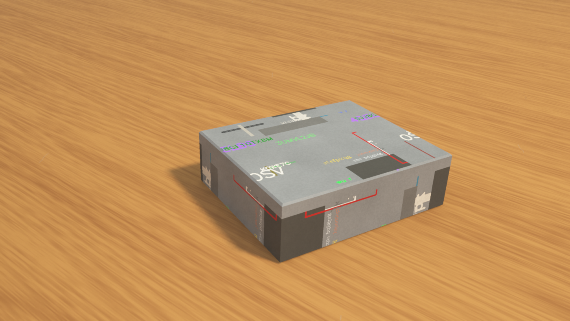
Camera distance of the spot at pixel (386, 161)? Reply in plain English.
Somewhere near 238mm.

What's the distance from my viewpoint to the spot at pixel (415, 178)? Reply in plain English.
Roughly 240mm from the viewpoint.

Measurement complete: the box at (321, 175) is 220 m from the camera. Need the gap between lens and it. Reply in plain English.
About 225mm, going by the photo. Is 220 m a typo?

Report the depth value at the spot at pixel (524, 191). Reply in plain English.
It's about 274mm away.

